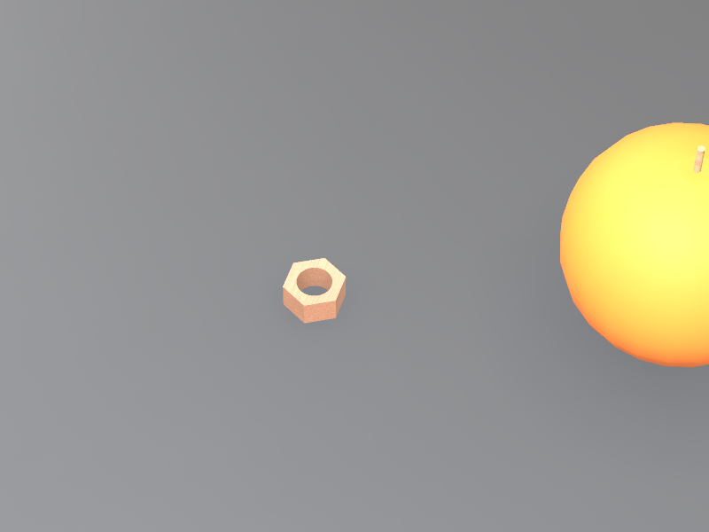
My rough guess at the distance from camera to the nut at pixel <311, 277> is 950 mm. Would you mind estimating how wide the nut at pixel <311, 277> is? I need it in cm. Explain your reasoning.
Distance: about 77.6 cm
Endpoints: (284, 295), (344, 285)
Span in the image = sqrt((344 - 284)^2 + (295 - 285)^2) = 61 px
Focal length: about 2250 px
True span = distance * span in the image / focal length = 77.6 * 61 / 2250 = 2.1 cm
